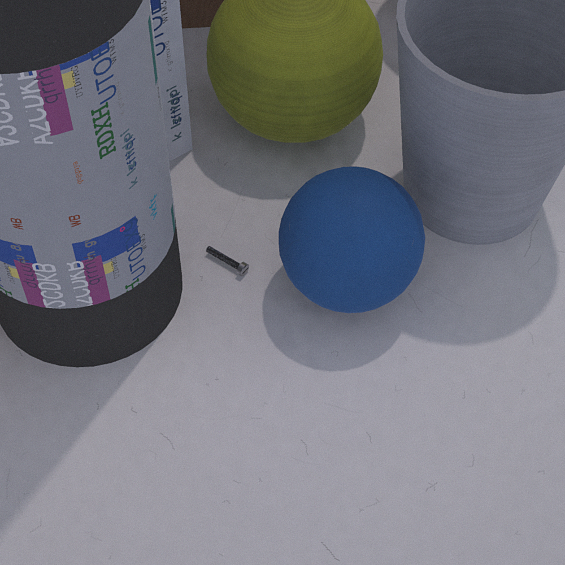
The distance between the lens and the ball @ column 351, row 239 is 36.9 centimetres.
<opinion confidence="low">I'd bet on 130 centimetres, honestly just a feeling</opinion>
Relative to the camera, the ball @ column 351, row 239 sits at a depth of 36.9 centimetres.
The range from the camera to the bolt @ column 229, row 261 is 42.1 centimetres.
